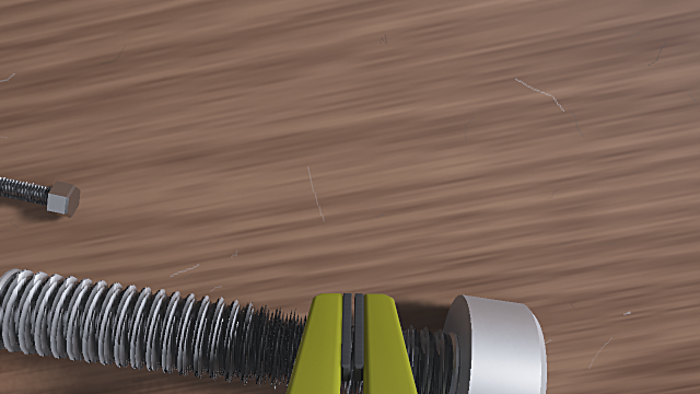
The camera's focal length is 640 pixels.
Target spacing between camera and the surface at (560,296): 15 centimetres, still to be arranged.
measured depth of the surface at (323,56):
15 centimetres
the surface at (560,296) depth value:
17 centimetres
